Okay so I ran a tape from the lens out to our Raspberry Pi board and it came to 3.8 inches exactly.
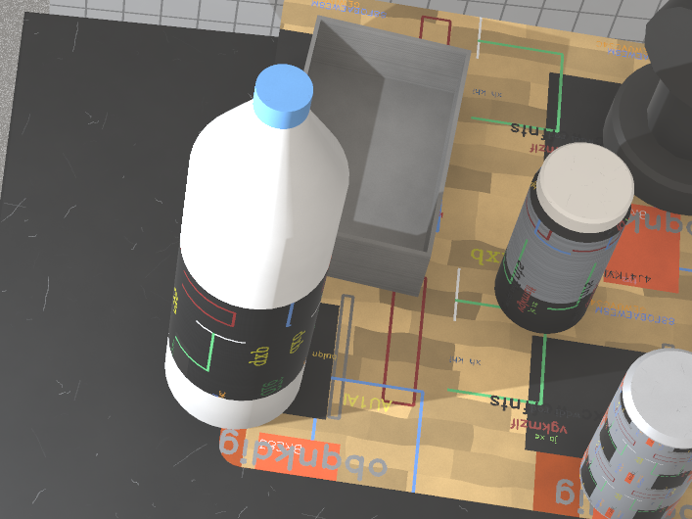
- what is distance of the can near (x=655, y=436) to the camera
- ~49.5 inches
